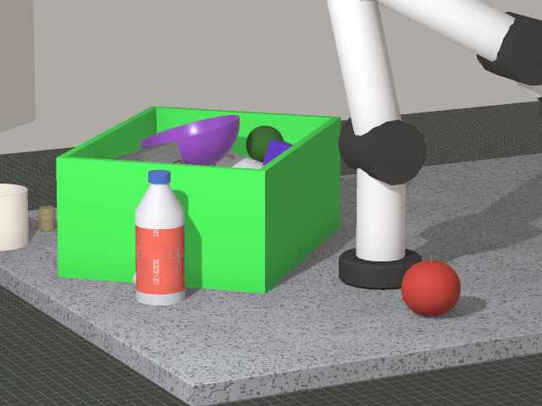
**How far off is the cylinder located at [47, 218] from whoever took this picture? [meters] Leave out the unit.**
3.5

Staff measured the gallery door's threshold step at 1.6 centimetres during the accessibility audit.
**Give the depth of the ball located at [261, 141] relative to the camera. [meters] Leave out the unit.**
3.43

